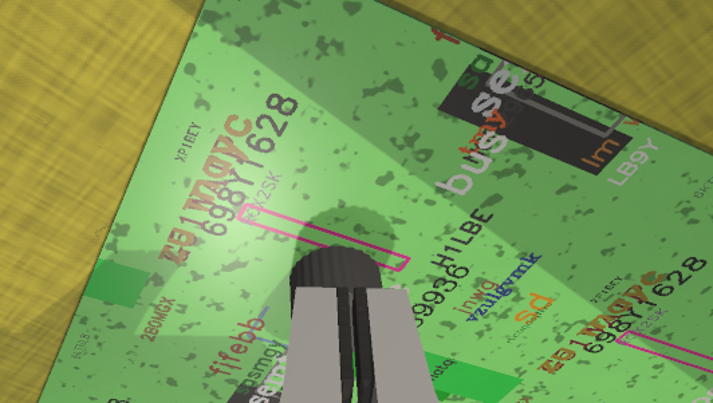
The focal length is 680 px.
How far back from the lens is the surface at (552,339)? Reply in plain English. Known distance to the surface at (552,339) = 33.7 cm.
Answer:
33.7 cm.
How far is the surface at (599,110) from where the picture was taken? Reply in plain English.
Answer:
Depth: 25 cm.
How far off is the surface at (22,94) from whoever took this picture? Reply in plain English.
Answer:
That's 22.2 cm.
